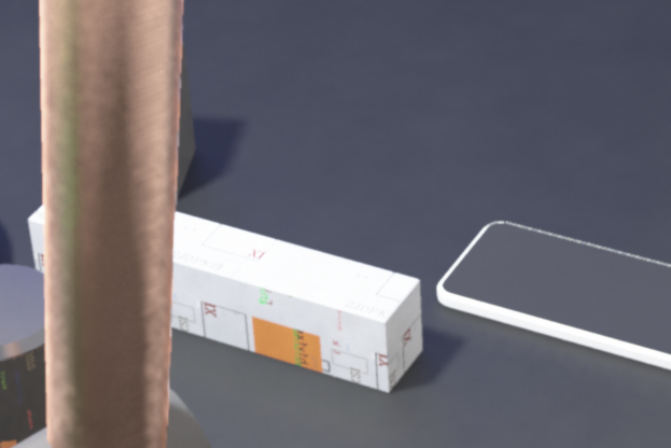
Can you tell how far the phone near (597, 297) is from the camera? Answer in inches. 46.6 in
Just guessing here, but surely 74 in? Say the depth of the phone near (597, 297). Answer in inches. 46.6 in
